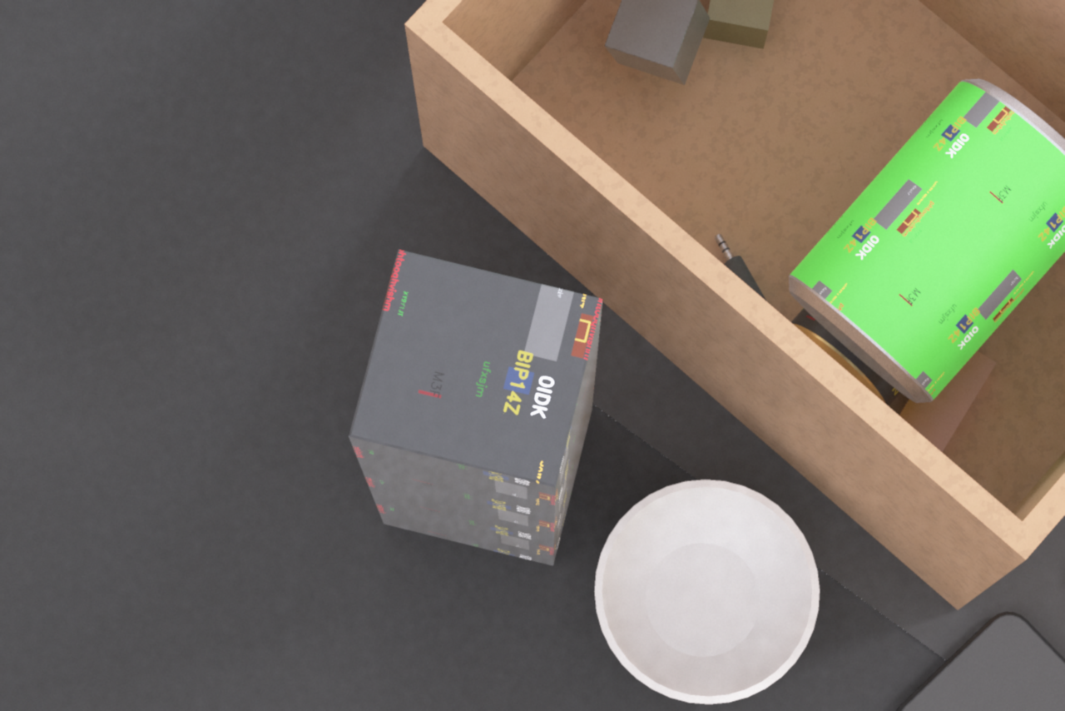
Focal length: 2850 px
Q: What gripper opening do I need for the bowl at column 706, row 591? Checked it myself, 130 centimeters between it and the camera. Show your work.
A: Depth ≈ 130.0 cm (as stated)
Edge pixels: (607, 641), (806, 542)
Size in the image = sqrt((806 - 607)^2 + (641 - 542)^2) = 222 px
Physical size = depth * size in the image / focal length = 130.0 * 222 / 2850 = 10.1 cm
